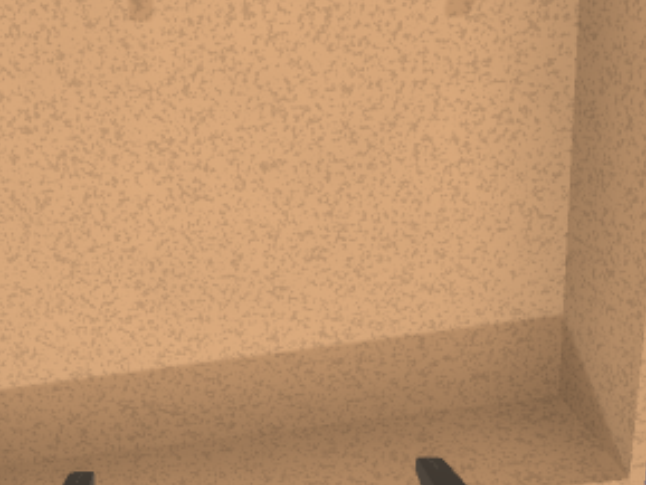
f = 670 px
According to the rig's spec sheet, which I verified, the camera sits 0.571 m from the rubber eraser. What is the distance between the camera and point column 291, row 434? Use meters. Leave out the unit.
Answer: 0.265
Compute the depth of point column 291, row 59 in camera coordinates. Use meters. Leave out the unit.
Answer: 0.215
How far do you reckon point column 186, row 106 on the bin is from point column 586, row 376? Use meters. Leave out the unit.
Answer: 0.169
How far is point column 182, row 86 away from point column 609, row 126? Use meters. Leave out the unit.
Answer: 0.131
